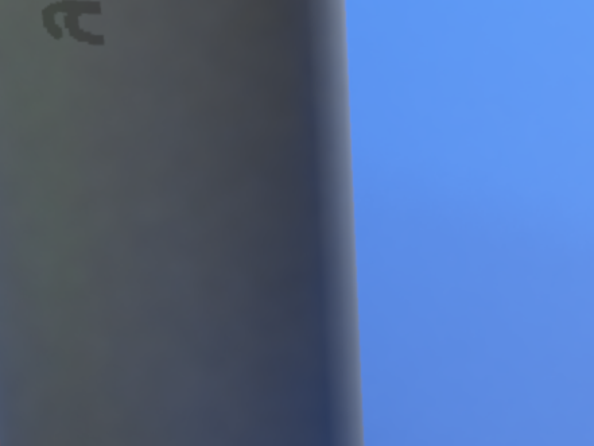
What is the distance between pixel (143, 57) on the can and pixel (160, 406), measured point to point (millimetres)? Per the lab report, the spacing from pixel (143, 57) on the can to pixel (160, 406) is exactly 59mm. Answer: 59mm.
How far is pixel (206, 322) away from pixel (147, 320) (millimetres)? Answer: Roughly 8mm.
